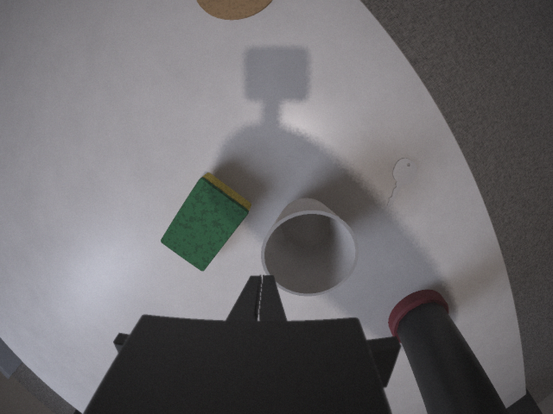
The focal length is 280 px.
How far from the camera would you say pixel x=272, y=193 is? It's about 30cm away.
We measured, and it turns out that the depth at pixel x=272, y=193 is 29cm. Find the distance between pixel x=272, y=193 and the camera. It's 29cm.
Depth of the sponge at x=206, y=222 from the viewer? It's 27.3cm away.
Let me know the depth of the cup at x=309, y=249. 29.9cm.
